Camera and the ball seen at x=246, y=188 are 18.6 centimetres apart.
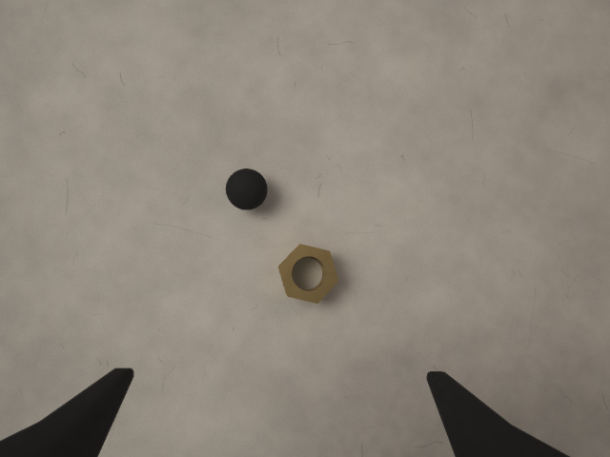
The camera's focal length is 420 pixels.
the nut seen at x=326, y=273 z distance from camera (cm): 19.1
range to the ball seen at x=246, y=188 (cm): 18.6
